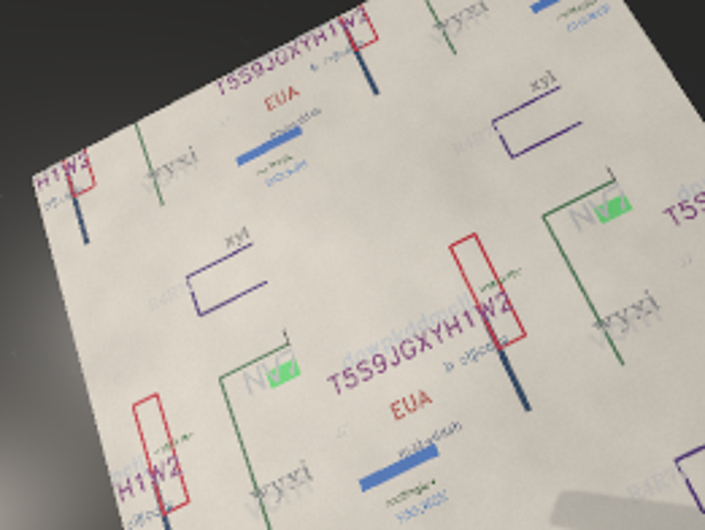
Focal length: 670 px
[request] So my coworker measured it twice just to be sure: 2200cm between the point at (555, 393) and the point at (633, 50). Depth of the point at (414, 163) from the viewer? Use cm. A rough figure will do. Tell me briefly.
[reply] 21cm or so.
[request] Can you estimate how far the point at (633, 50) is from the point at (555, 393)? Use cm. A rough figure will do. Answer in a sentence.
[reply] That 2200cm doesn't fit this picture. I'd estimate 11cm.
